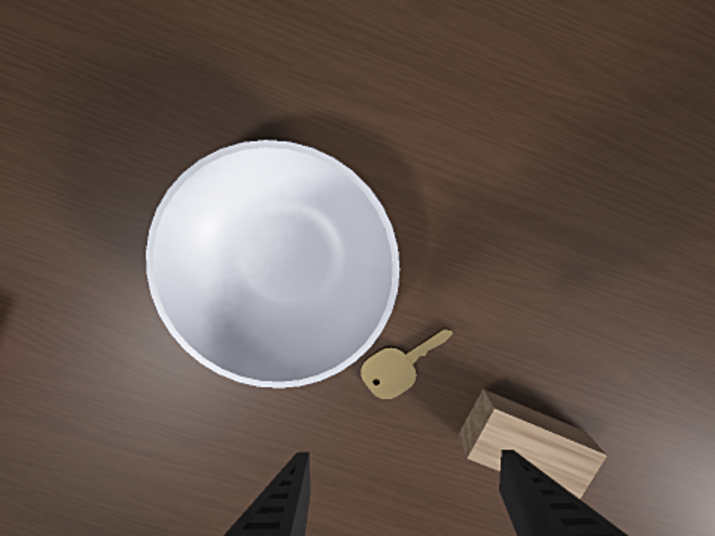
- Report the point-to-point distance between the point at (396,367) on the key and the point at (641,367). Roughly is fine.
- 13 cm
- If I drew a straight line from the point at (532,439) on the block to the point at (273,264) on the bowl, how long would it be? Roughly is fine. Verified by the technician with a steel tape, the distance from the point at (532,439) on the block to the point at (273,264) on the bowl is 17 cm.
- 17 cm
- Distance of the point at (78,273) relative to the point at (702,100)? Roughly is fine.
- 34 cm
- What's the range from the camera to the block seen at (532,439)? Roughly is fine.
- 24 cm
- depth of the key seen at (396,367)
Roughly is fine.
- 25 cm
